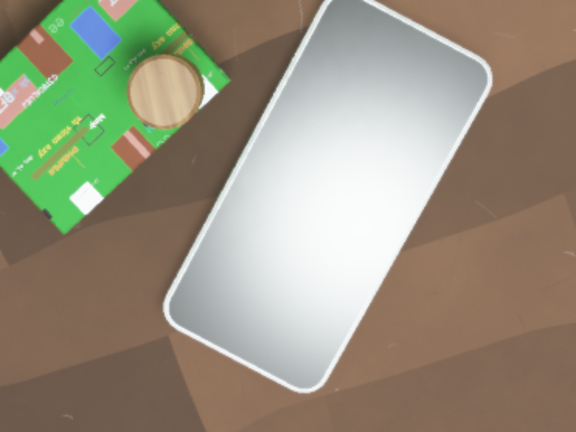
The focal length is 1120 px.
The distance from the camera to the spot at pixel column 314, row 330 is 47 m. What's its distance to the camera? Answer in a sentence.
That 47 m doesn't fit this picture. I'd estimate 47.1 centimeters.
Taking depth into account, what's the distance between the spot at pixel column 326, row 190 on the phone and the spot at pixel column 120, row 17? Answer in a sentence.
That's roughly 11.1 centimeters.
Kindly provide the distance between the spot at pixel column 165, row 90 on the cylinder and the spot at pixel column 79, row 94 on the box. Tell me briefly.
About 5.3 centimeters.
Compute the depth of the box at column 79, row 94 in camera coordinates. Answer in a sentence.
Its depth is about 42.3 centimeters.
